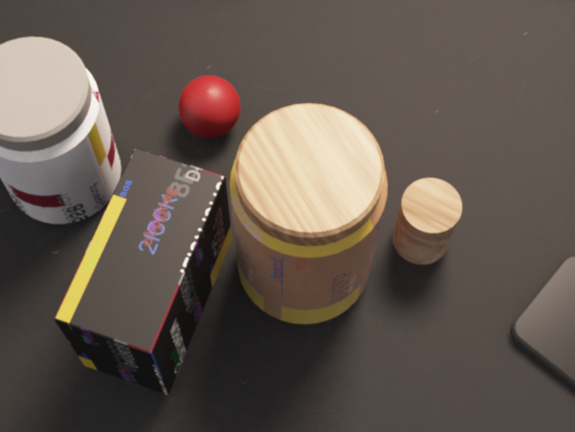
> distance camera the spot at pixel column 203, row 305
About 0.598 metres
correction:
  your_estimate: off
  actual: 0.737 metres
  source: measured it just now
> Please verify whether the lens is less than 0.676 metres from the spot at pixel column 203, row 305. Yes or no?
No
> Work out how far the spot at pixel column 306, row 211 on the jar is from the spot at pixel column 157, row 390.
About 0.204 metres
